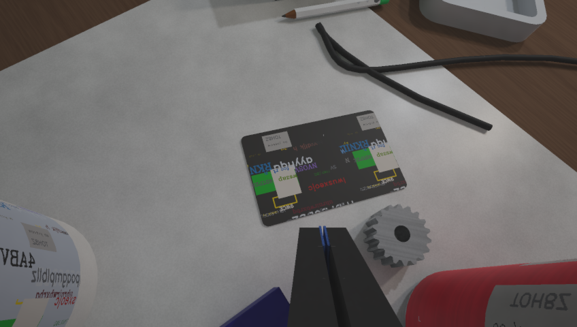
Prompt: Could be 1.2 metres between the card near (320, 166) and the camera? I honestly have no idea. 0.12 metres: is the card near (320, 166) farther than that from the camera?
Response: Yes.

